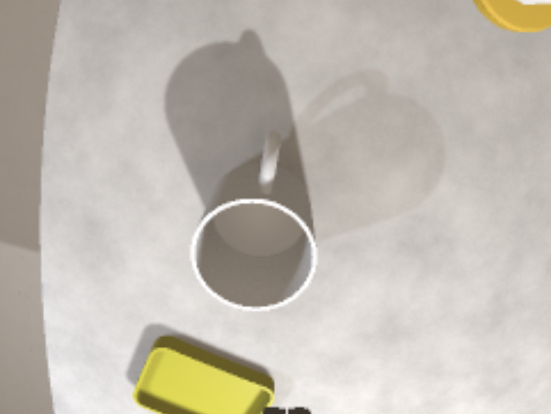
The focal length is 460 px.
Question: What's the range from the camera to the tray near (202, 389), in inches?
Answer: Roughly 18.2 inches

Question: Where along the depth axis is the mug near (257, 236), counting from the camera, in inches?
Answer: Roughly 15.4 inches

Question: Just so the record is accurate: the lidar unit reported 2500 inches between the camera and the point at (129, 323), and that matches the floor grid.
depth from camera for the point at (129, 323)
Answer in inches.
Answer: About 17.2 inches, going by the photo. Is 2500 inches a typo?

